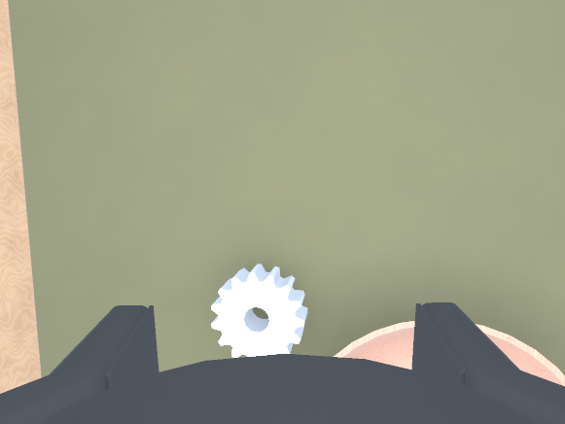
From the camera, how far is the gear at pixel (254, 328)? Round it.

0.23 m

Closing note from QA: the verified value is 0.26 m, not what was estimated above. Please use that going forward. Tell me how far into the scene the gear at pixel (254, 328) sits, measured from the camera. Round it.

0.26 m

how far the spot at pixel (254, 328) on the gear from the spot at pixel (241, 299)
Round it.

0.02 m

